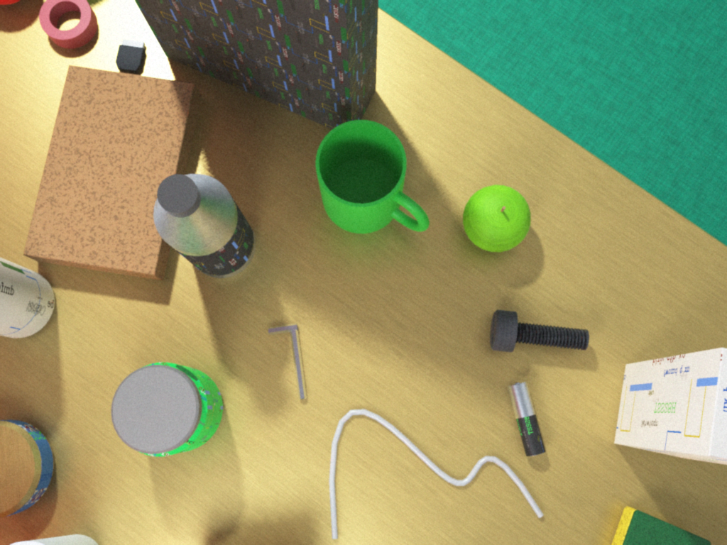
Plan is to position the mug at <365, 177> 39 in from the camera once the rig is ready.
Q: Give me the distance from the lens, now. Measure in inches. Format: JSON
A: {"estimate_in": 29}
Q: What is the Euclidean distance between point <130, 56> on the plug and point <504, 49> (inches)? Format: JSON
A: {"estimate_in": 34}
